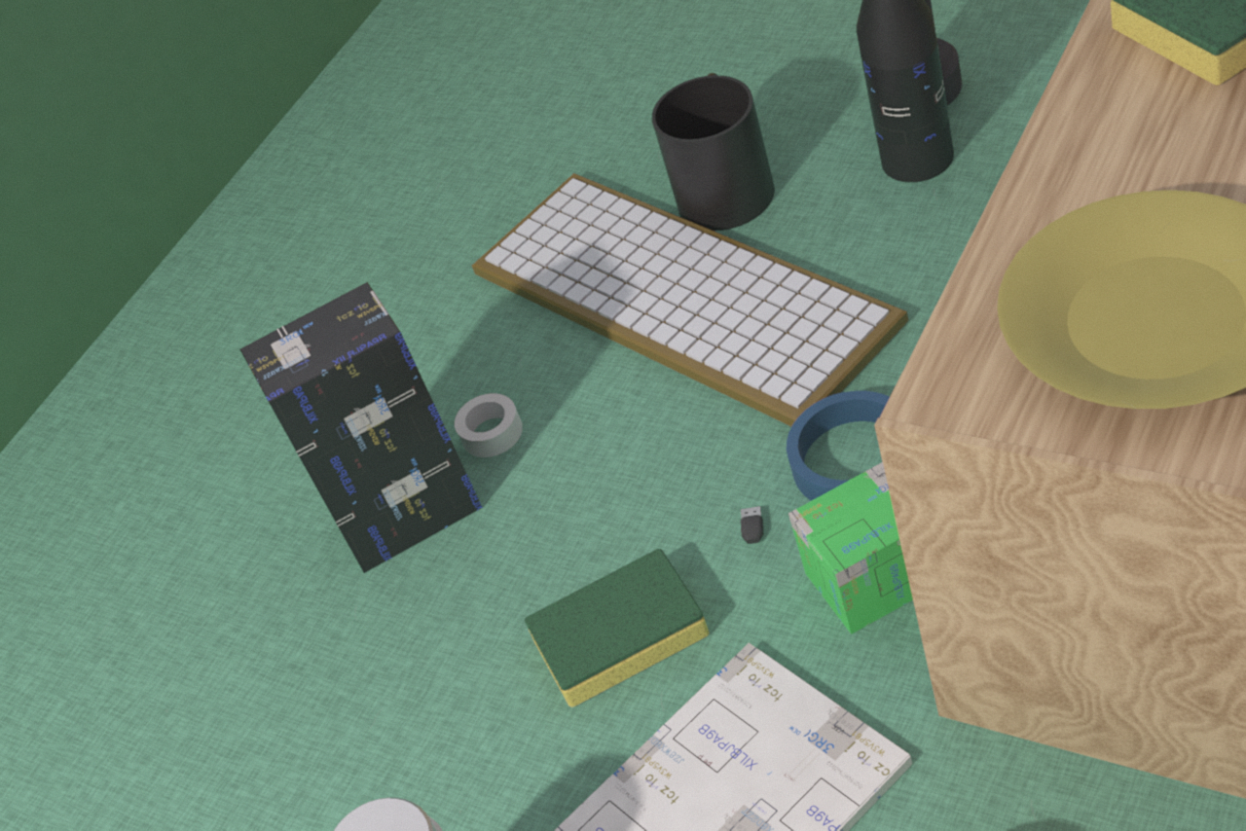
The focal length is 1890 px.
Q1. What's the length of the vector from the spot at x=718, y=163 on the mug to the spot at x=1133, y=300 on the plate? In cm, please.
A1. About 55.3cm.

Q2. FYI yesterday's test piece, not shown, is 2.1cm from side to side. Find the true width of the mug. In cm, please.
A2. My estimate is 8.1cm.

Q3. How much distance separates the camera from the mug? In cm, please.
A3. Depth: 150.5cm.

